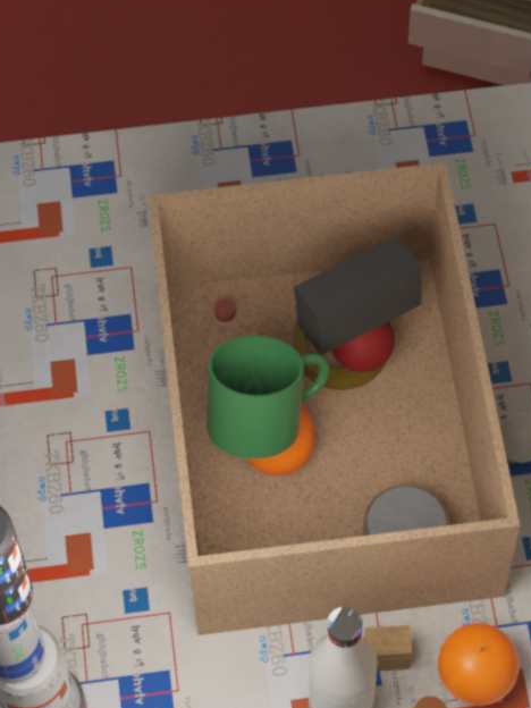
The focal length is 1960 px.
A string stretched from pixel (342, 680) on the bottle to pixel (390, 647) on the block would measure 14 cm.
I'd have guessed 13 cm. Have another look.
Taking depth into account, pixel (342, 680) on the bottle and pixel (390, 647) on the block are 14 cm apart.
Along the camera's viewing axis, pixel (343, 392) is 202 cm out.
